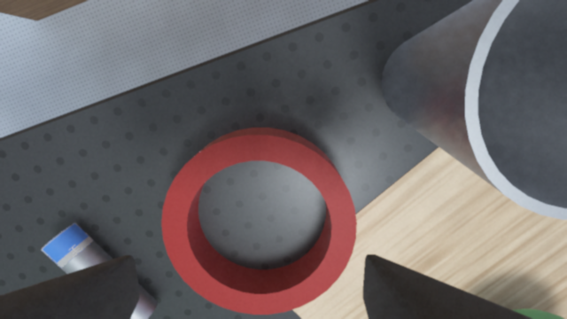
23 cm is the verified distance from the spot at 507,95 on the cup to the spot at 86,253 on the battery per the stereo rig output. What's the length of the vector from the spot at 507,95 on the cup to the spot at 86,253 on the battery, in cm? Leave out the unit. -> 23
